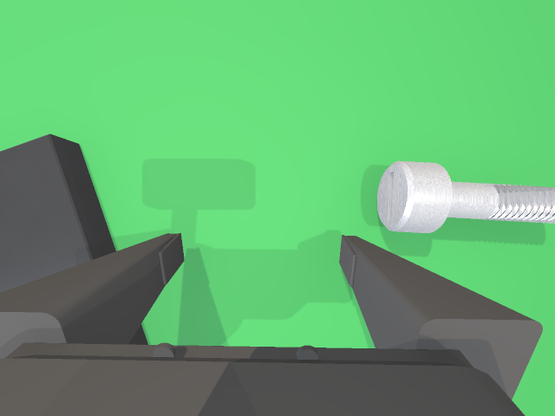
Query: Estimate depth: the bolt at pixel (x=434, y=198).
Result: about 10.9 cm
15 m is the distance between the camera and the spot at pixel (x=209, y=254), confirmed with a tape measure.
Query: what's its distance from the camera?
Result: I think there's been a mix-up: it looks like 14.6 cm, not 15 m.
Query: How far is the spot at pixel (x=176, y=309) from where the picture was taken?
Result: about 14.5 cm
